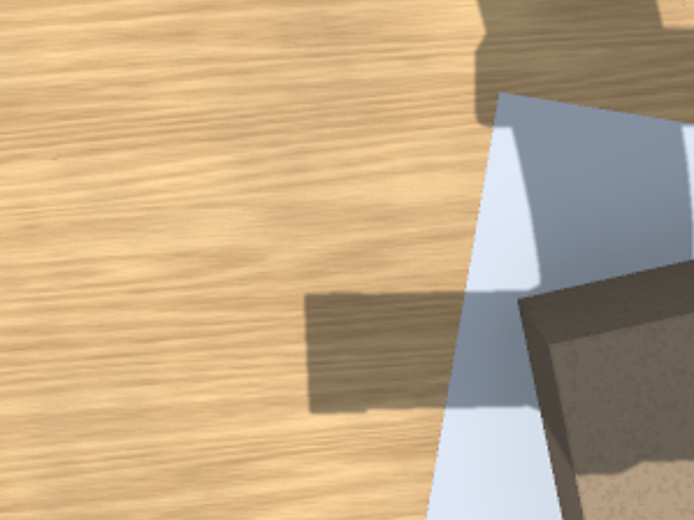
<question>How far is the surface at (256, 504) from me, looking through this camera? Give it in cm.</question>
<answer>That's 41.2cm.</answer>
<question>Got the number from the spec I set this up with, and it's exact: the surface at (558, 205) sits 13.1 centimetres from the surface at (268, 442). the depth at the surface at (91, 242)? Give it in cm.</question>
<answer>40.1cm from the camera.</answer>
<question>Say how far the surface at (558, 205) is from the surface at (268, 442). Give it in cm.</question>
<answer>It comes to 13.1cm.</answer>
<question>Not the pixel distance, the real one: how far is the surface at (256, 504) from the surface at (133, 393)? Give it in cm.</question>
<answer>I get 5.9cm.</answer>
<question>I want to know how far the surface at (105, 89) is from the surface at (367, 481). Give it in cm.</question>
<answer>It comes to 16.2cm.</answer>
